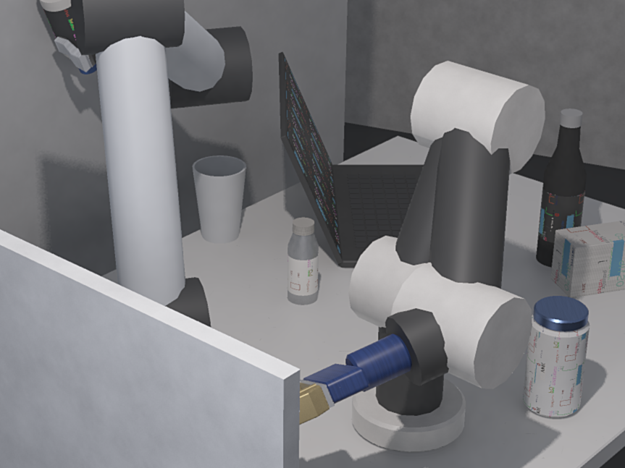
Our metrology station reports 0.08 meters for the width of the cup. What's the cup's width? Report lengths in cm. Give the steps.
Actual size = 8.0 cm (given)
There's nothing to calculate: the width is 8.0 cm.
